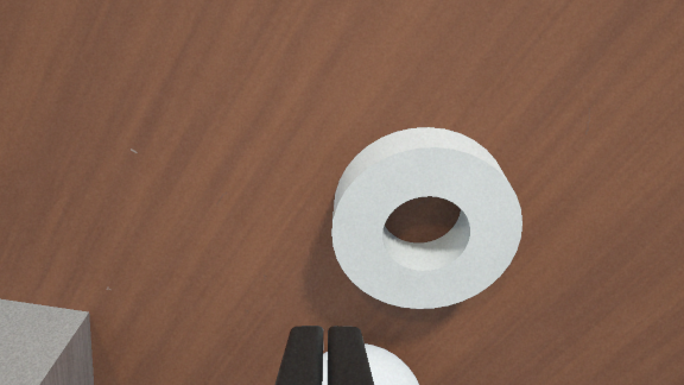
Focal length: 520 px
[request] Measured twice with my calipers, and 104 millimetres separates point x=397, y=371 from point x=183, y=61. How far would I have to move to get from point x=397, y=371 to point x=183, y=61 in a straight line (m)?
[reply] 0.104 meters.
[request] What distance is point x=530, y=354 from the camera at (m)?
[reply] 0.173 meters.
